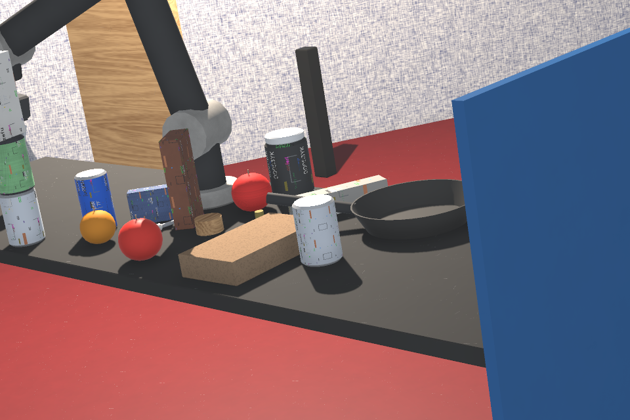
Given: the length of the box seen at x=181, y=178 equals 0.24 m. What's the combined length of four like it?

0.96 m.

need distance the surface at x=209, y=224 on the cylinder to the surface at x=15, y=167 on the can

Approximately 0.51 m.

